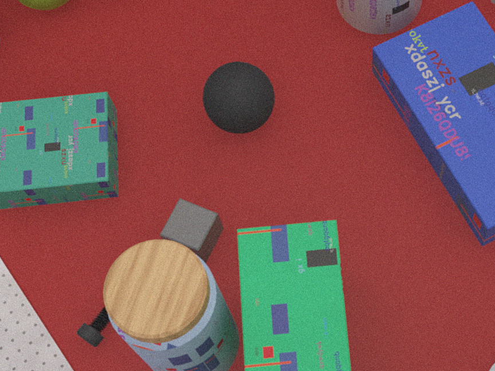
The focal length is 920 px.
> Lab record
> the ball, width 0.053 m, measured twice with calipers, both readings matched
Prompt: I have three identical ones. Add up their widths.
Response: 0.159 m

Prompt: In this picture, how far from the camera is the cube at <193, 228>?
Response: 0.657 m

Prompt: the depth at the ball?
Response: 0.673 m

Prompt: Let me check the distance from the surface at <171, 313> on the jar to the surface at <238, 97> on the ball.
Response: 0.207 m

